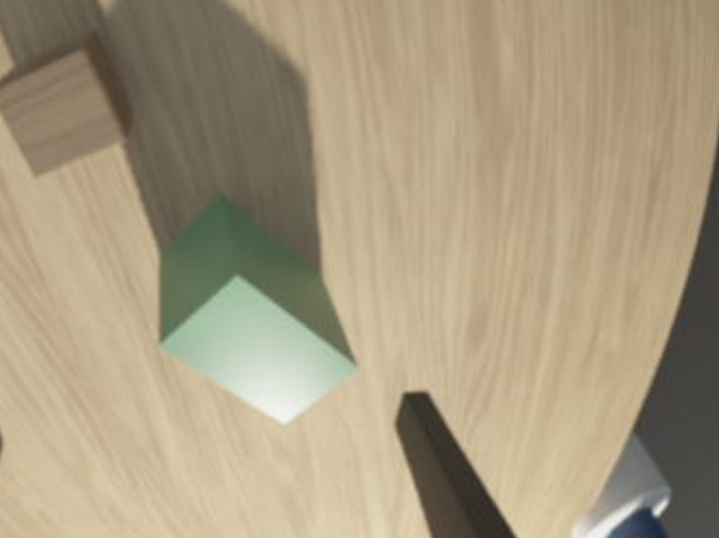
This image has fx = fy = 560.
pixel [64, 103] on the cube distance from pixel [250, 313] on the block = 6.9 cm.
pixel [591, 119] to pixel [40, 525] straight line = 31.7 cm.
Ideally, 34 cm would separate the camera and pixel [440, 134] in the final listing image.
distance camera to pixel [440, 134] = 17.7 cm.
